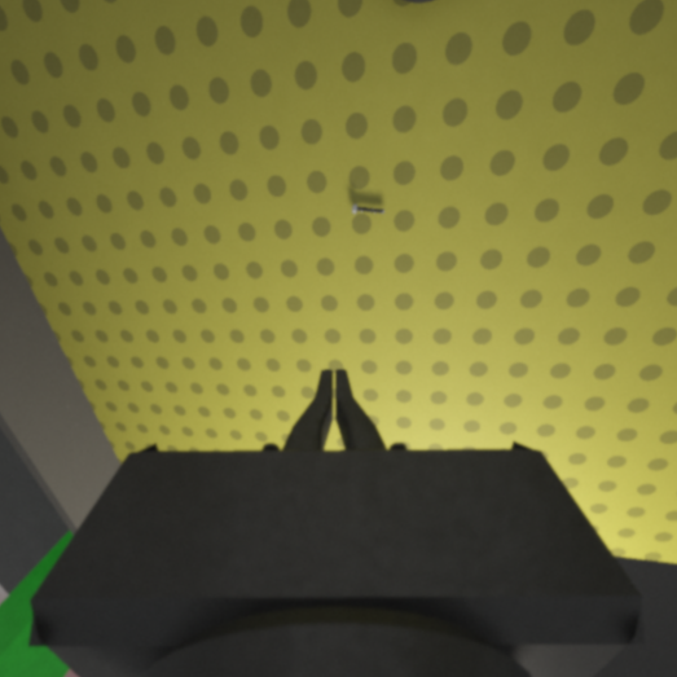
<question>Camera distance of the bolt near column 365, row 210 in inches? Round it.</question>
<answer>15 in</answer>
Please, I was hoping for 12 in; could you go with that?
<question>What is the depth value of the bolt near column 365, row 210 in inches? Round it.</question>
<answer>15 in</answer>
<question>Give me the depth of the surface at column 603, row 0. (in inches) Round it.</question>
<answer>11 in</answer>
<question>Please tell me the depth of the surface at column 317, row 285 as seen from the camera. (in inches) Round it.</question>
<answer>17 in</answer>
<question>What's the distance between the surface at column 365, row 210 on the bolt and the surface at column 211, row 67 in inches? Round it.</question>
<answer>9 in</answer>
